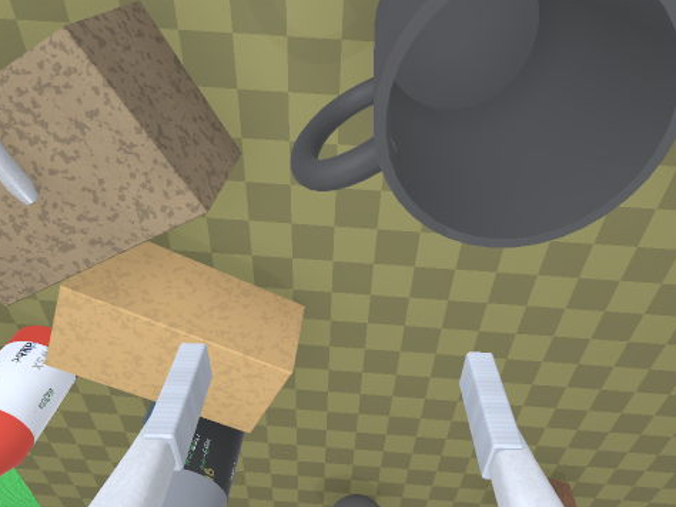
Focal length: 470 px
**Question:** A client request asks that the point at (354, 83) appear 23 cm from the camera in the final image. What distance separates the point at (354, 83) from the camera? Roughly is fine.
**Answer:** 22 cm.

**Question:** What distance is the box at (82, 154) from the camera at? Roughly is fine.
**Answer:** 18 cm.

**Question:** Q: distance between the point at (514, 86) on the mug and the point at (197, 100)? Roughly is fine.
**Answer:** 14 cm.

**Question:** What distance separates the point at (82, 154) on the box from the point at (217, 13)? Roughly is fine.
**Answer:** 8 cm.

